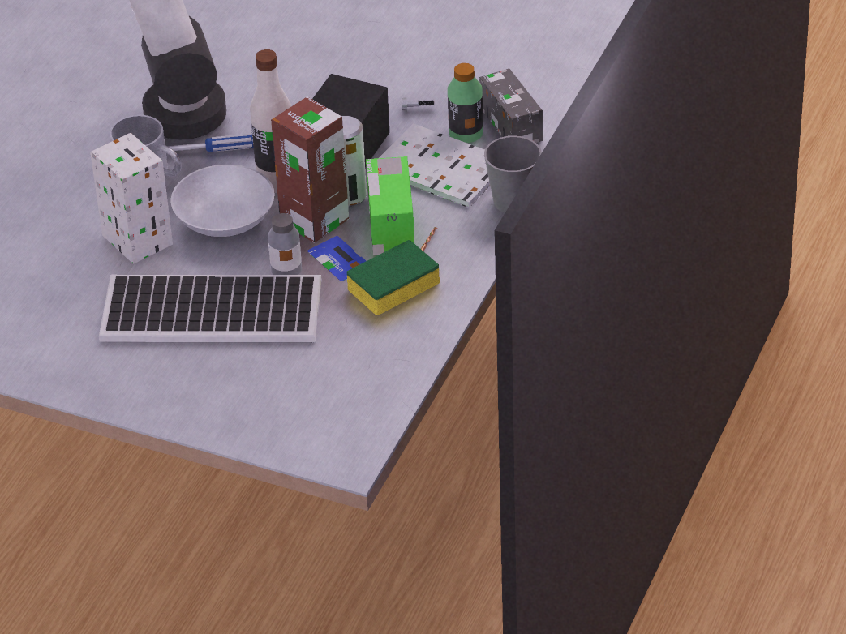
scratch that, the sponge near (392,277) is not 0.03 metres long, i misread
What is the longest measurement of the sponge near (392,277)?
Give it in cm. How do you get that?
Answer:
Distance from the camera ≈ 387.3 cm
Edges: (355, 296), (431, 258)
Apparent span = sqrt((431 - 355)^2 + (296 - 258)^2) = 85 px
Focal length ≈ 2740 px
Real span = distance from the camera * apparent span / focal length = 387.3 * 85 / 2740 = 12.0 cm
